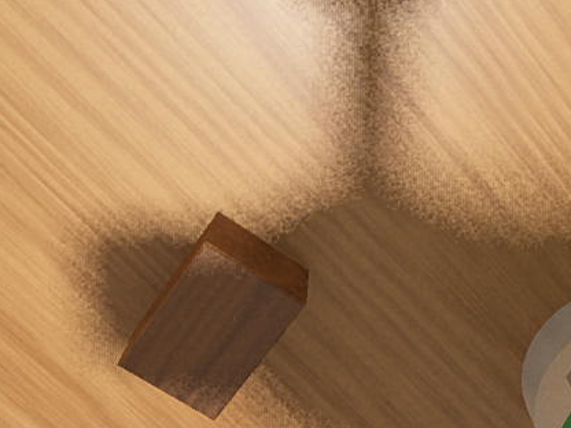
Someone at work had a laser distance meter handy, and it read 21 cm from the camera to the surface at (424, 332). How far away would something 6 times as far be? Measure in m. 1.26 m
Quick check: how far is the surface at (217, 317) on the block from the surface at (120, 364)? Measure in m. 0.03 m
